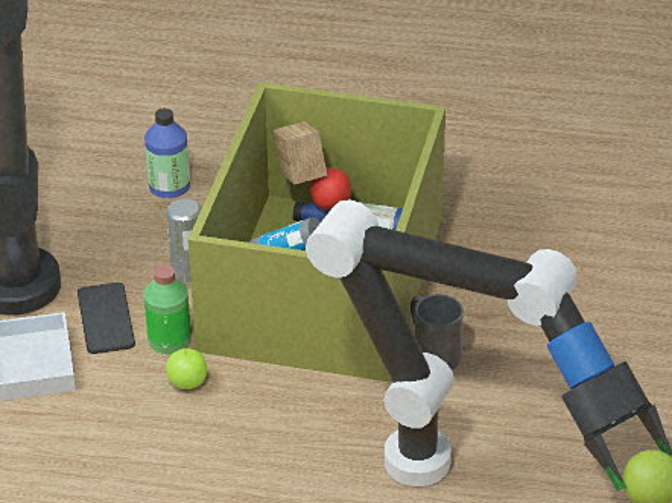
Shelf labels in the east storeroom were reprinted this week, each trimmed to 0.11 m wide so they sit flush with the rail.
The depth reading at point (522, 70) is 3.7 m.
